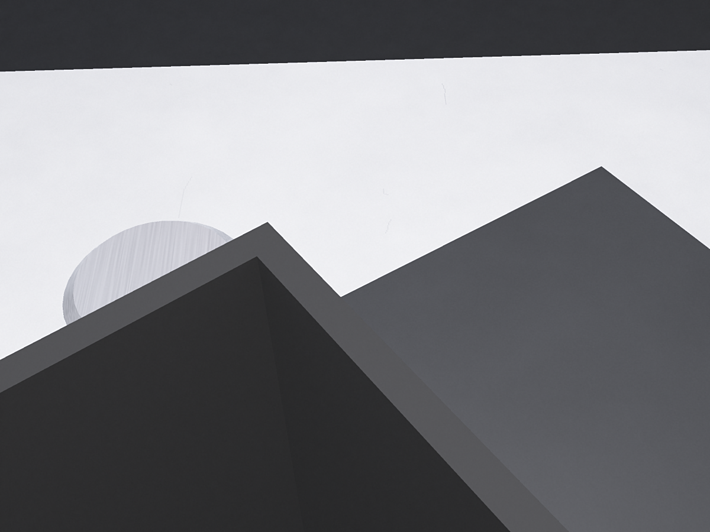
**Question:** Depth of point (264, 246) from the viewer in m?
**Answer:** 0.185

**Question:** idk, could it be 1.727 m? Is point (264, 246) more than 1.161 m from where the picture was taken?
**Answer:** No.

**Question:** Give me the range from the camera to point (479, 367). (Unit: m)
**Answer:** 0.317

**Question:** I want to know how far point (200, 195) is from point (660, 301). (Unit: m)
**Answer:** 0.242

